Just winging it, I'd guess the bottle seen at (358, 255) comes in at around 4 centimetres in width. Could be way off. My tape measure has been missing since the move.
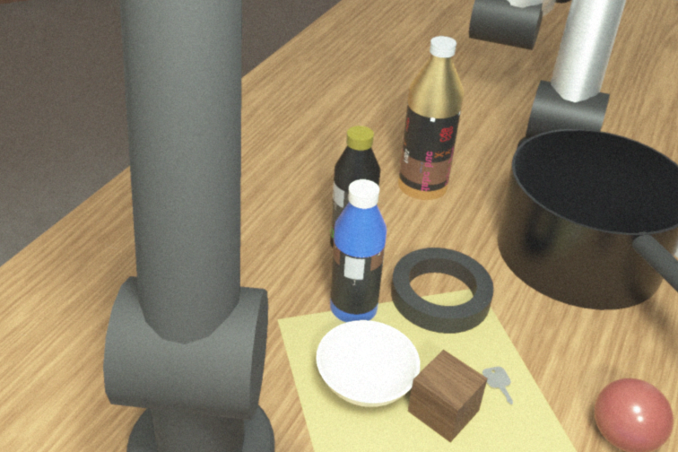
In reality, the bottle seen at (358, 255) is 5 centimetres wide.
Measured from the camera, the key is 77 centimetres away.
